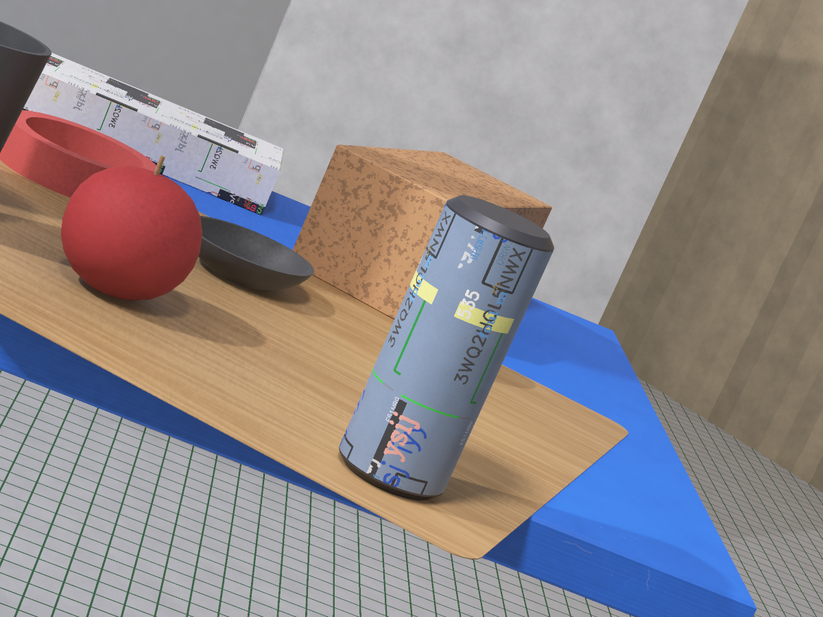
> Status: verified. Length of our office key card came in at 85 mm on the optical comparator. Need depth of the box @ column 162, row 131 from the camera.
1309 mm.
